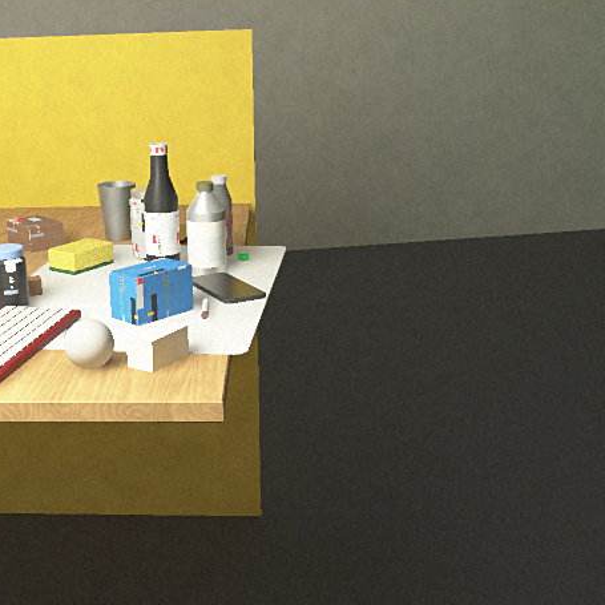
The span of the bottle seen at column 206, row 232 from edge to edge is 0.06 metres.
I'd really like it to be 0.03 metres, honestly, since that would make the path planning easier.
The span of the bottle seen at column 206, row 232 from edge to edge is 0.06 metres.
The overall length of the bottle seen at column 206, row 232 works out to 0.16 metres.
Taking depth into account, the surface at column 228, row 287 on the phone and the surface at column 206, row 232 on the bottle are 0.13 metres apart.
